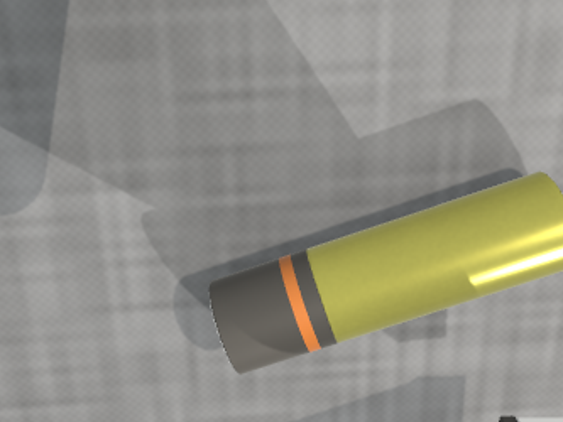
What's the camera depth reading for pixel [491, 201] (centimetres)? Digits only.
9.9
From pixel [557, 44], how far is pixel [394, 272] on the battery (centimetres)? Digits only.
3.8
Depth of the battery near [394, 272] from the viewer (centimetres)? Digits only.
9.7
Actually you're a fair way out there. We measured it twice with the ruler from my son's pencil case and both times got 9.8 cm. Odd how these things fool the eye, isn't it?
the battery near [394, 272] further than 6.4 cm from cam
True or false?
true
